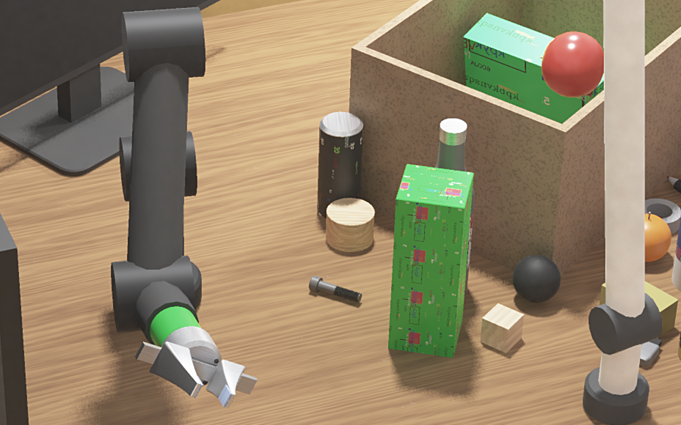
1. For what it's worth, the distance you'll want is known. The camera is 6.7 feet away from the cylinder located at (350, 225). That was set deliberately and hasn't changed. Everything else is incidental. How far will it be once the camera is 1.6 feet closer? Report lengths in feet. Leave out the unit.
5.1
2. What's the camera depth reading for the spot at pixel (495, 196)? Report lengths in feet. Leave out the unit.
6.6
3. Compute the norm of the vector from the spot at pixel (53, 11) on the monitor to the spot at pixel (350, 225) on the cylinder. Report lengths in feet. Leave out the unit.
1.2
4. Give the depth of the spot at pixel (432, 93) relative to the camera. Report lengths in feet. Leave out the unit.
6.6
